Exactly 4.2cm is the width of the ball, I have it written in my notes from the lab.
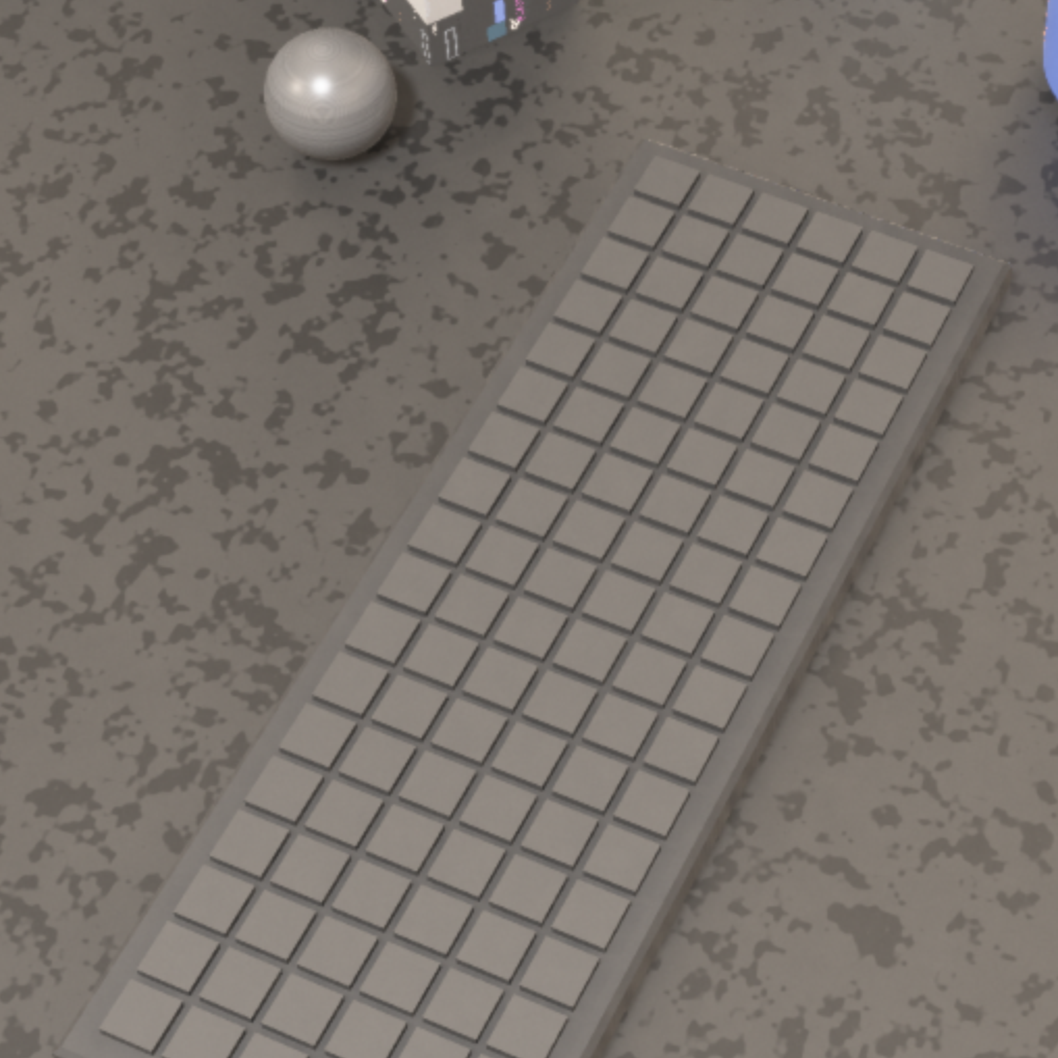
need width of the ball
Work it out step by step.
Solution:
Real size = 4.2 cm (your figure)
There's nothing to calculate: the width is 4.2 cm.
